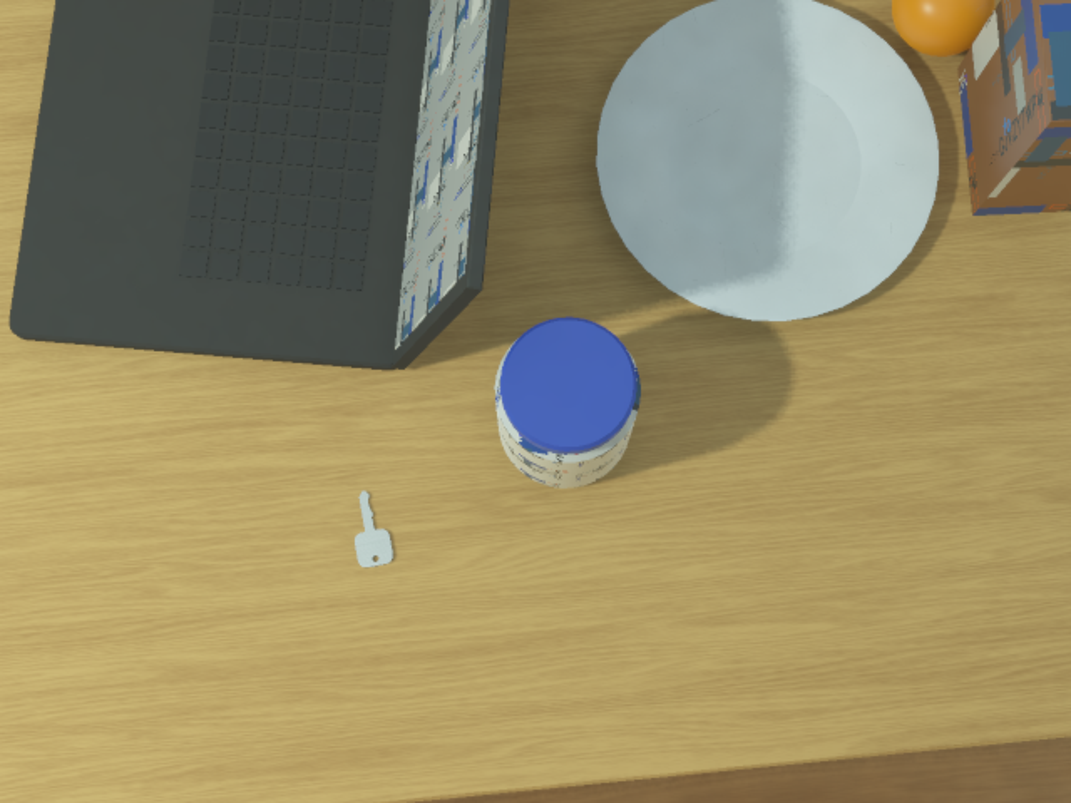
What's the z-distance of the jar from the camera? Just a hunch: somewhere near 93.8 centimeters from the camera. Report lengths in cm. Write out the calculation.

True span ≈ 7.6 cm
Opposite edges: (496, 403), (638, 403)
Span in the image = 638 − 496 = 142 px
Focal length ≈ 1780 px
Depth = focal length × true span ÷ span in the image = 1780 × 7.6 ÷ 142 = 95.3 cm
